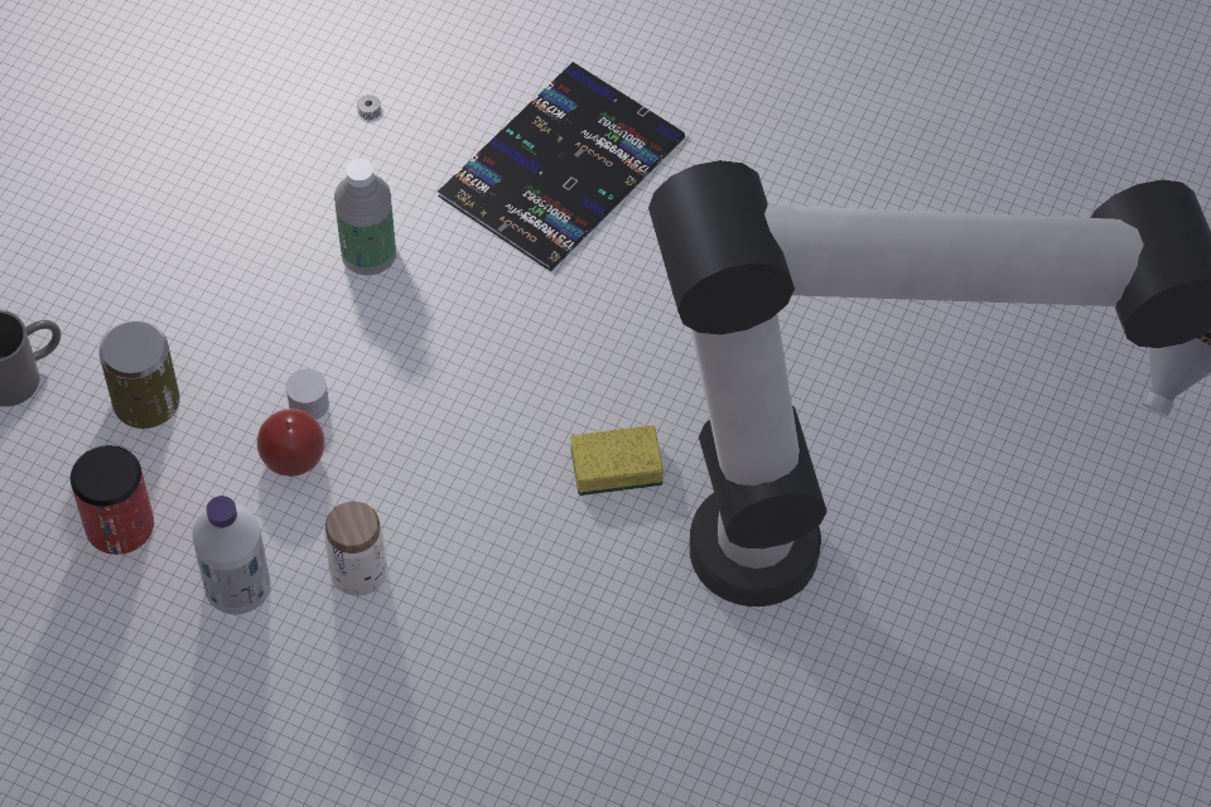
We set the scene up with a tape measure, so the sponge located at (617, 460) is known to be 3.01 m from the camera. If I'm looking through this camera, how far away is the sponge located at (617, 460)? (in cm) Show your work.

Depth = 301.0 cm, as given
So the depth is 301.0 cm.
